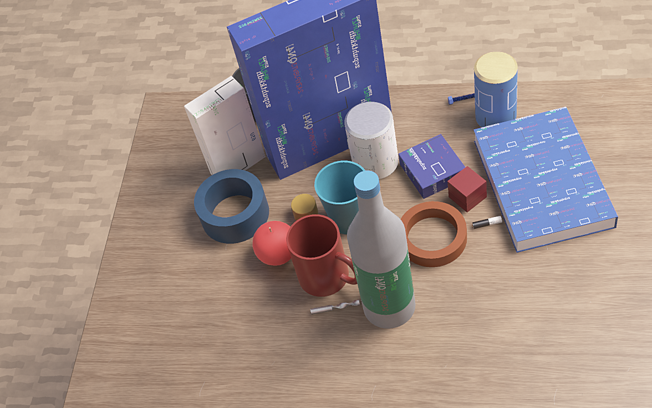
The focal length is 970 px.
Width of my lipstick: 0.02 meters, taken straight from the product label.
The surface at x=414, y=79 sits 2.67 meters from the camera.
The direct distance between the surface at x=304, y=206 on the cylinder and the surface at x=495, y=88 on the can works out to 0.34 meters.
